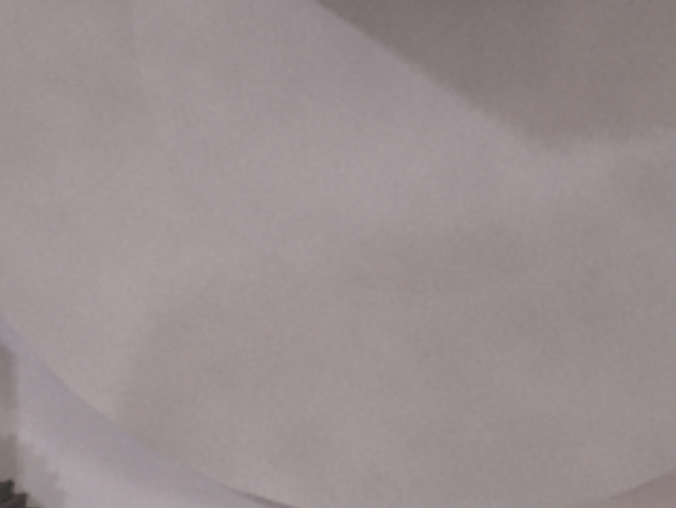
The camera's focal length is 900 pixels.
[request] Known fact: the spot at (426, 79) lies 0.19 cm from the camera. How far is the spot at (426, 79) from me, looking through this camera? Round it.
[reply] That 0.19 cm doesn't fit this picture. I'd estimate 0.19 metres.
